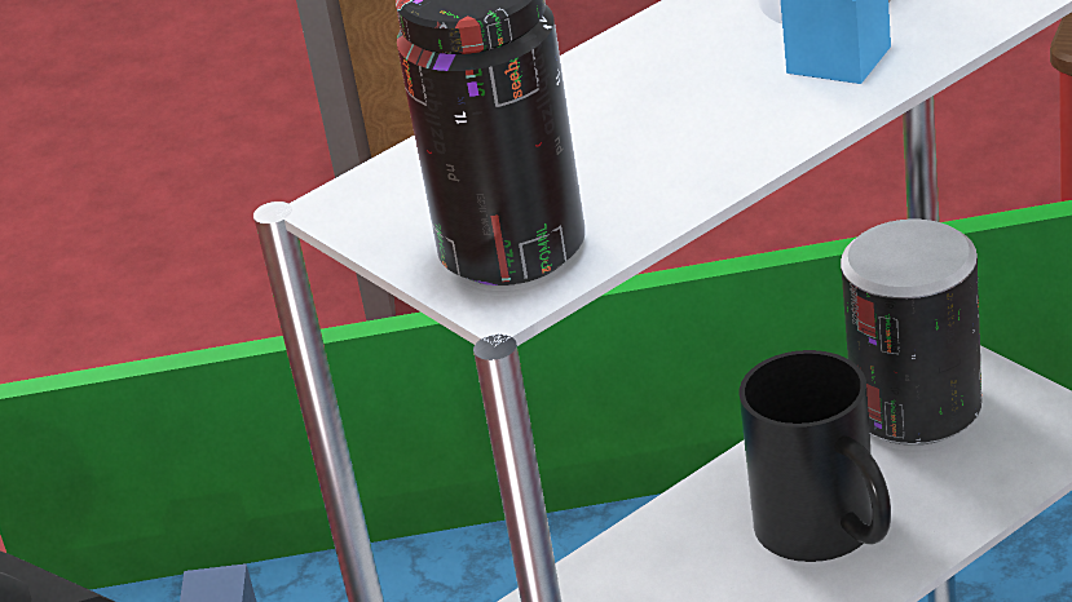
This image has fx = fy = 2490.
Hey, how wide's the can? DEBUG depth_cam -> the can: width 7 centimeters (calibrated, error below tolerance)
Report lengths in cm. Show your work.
True size ~ 7.0 cm (given)
Answer: 7.0 cm
